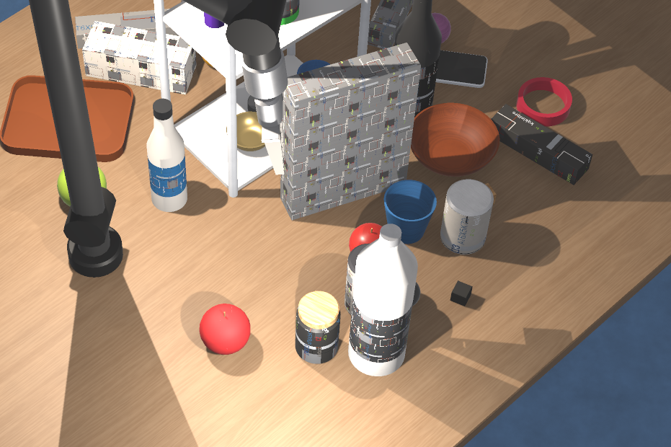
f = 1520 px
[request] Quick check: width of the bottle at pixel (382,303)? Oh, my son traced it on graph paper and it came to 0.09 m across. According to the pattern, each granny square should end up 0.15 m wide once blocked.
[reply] 0.09 m
